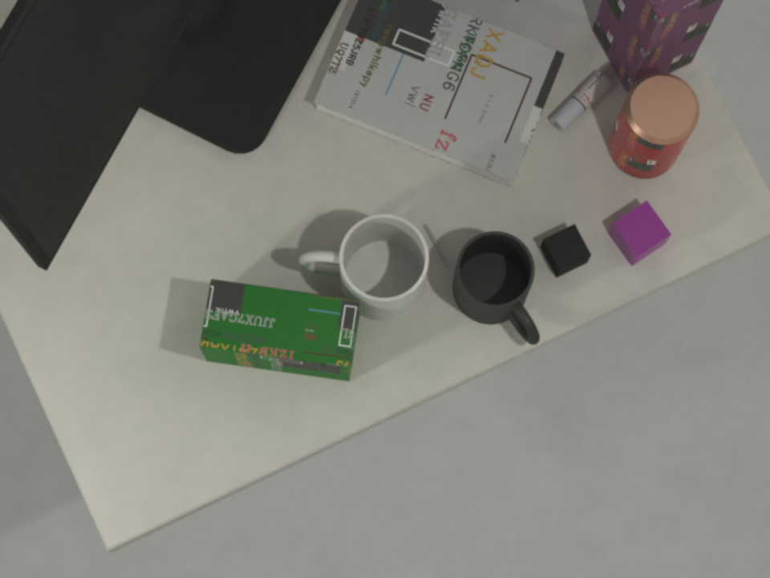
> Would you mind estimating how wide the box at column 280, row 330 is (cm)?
8 cm.
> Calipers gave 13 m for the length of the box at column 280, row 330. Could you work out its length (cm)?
That 13 m doesn't fit this picture. I'd estimate 13 cm.
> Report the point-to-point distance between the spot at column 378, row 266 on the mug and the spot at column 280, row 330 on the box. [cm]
13 cm.
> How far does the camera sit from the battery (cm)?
173 cm.
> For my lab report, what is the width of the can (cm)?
6 cm.
